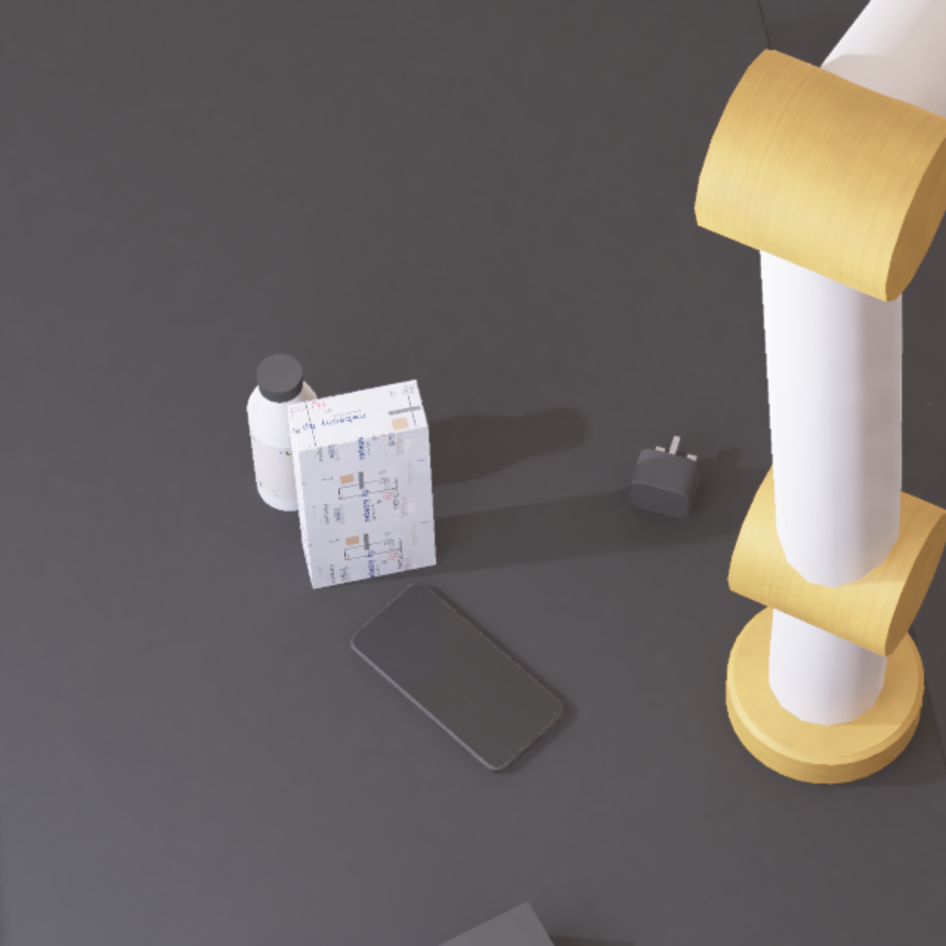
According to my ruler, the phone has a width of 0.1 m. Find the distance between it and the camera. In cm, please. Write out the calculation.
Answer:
Real size = 10.0 cm, as given
Endpoints: (425, 714), (489, 640)
Size in pixels = √((489 - 425)² + (714 - 640)²) = 98 px
Focal length ≈ 4150 px
Depth = focal length · real size / size in pixels = 4150 · 10.0 / 98 = 423.5 cm
